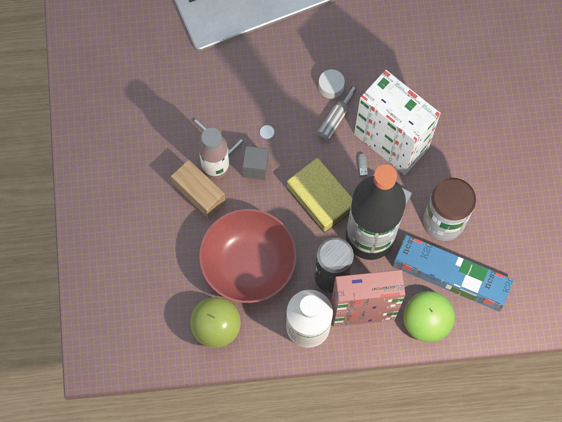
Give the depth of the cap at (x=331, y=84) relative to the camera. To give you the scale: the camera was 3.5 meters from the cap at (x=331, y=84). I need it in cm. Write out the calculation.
Depth ≈ 350.0 cm, as given
There's nothing to calculate: the depth is 350.0 cm.
